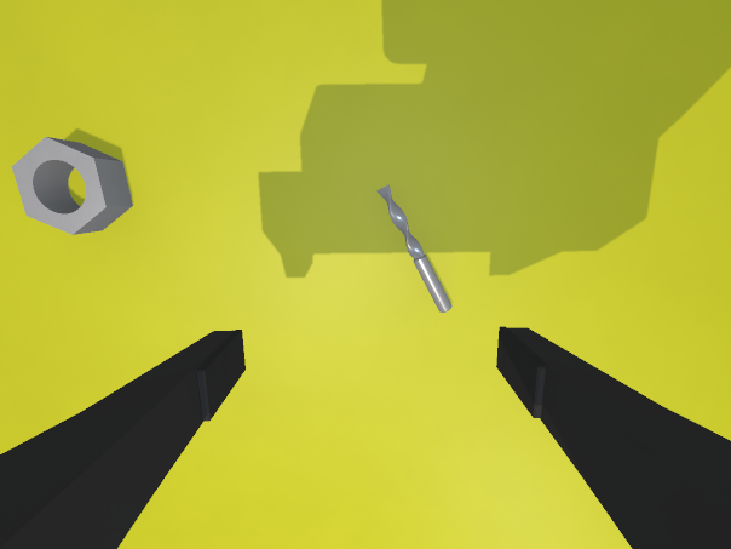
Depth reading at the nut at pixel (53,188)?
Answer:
183 mm
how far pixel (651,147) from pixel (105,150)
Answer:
276 mm
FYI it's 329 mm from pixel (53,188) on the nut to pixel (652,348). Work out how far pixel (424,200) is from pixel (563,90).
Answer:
85 mm
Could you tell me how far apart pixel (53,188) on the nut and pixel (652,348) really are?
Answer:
329 mm
